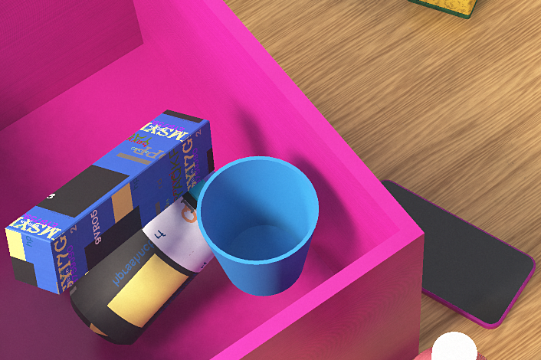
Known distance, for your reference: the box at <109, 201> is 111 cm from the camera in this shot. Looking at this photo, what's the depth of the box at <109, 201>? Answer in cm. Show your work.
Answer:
Distance from the camera = 111.0 cm (from the question)
No estimate is needed, so the answer is 111.0 cm.
